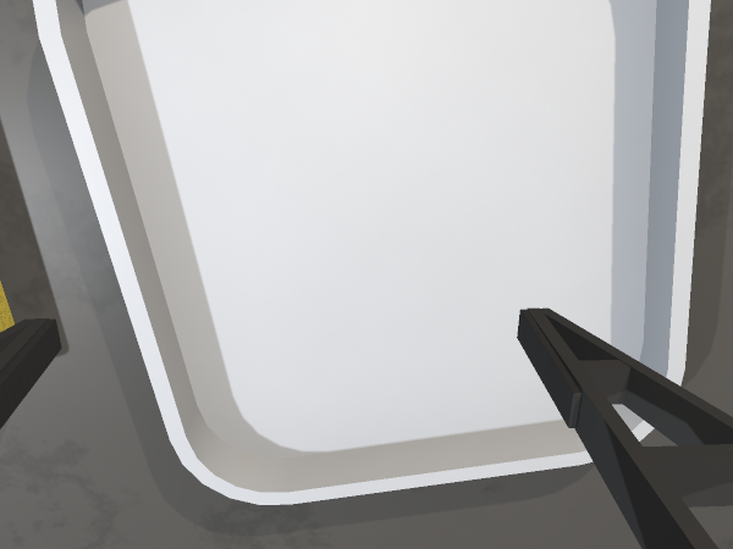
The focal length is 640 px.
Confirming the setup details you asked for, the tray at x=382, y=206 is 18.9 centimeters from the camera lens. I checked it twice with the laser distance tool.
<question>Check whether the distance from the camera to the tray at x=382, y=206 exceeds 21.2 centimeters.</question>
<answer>no</answer>
